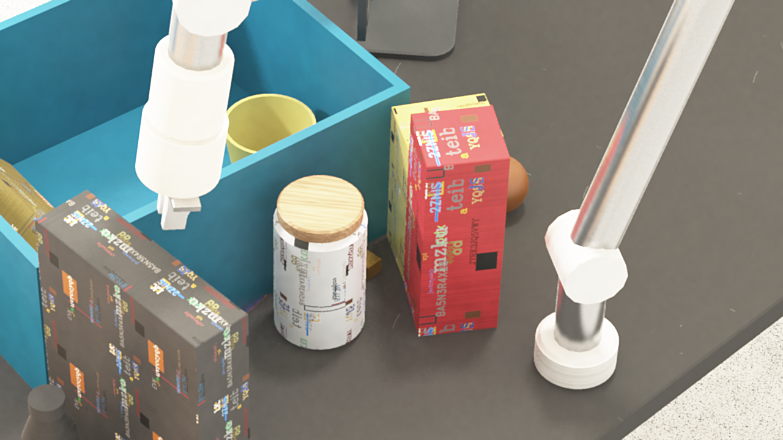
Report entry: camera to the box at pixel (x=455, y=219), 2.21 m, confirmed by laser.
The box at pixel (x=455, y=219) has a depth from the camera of 2.21 m.
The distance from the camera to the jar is 2.2 m.
